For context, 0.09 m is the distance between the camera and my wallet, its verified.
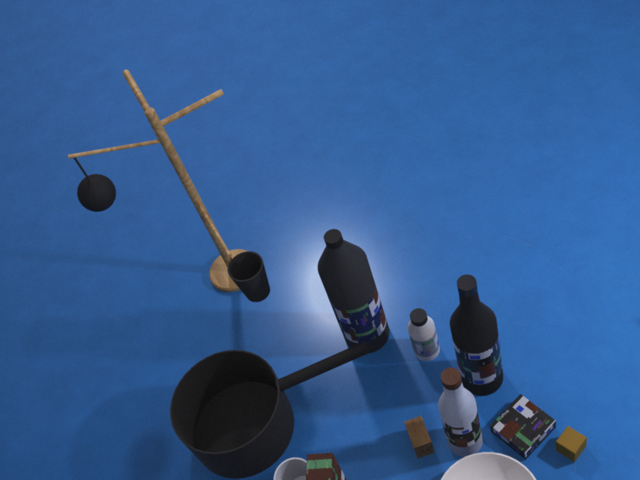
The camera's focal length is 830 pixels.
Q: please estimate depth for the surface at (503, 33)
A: 2.05 m.
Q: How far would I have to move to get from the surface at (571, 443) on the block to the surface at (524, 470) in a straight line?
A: 0.09 m.
